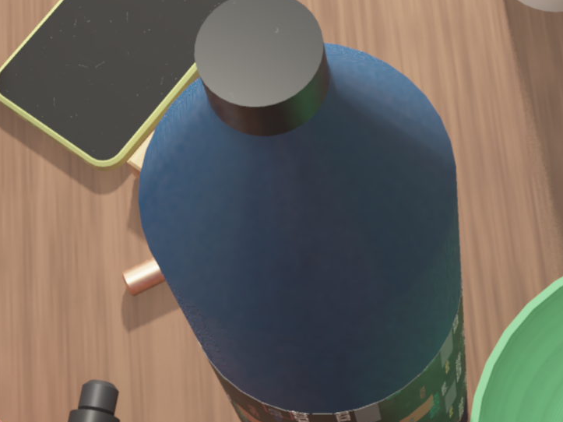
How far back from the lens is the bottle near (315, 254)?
41.7 centimetres

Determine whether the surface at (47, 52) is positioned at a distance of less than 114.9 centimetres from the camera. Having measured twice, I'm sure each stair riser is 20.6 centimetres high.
Yes

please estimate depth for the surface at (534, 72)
71.3 centimetres

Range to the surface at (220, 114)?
38.7 centimetres

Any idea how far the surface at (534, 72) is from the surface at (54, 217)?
21.7 centimetres

